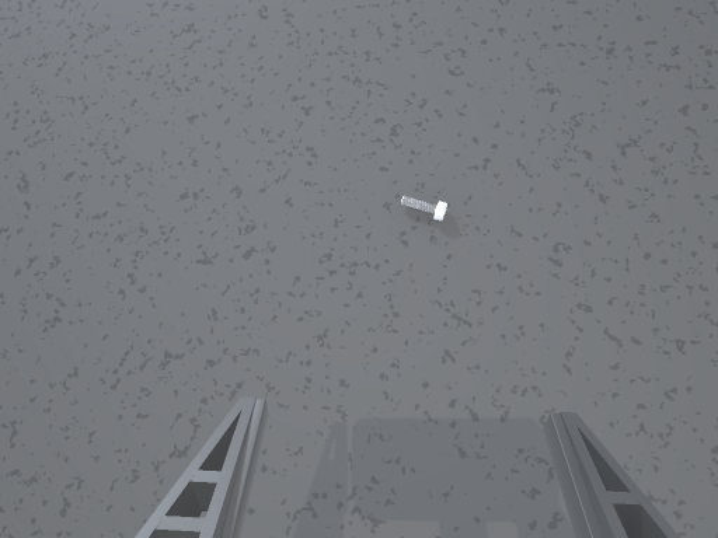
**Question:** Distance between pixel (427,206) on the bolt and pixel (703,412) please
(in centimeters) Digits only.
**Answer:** 18.5

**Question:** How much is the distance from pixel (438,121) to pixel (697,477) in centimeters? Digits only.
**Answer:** 24.8

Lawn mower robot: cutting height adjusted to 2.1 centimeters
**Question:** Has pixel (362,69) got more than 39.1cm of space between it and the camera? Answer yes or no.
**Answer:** no

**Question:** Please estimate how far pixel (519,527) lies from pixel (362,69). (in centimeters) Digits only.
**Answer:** 29.9

